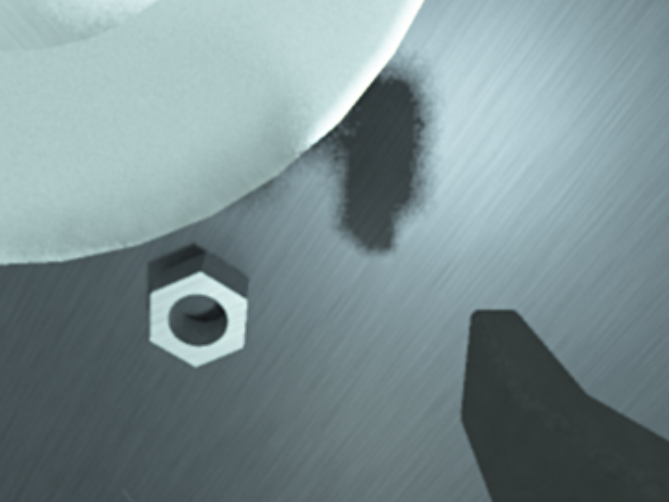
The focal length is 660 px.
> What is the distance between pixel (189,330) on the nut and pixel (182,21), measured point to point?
2.6 inches
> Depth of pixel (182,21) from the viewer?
4.5 inches
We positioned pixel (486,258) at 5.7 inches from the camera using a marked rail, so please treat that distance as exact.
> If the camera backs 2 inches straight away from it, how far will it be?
7.7 inches
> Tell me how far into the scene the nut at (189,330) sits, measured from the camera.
5.6 inches
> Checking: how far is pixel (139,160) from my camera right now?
4.5 inches
